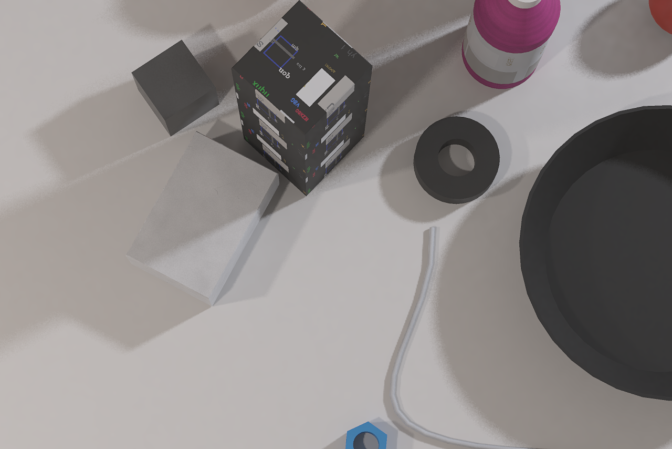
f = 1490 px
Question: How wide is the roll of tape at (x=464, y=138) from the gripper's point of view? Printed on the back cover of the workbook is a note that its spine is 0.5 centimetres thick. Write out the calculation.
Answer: Depth ~ 122.7 cm
Edges: (415, 150), (497, 170)
Size in pixels = sqrt((497 - 415)**2 + (170 - 150)**2) = 84 px
Actual size = depth * size in pixels / focal length = 122.7 * 84 / 1490 = 6.9 cm
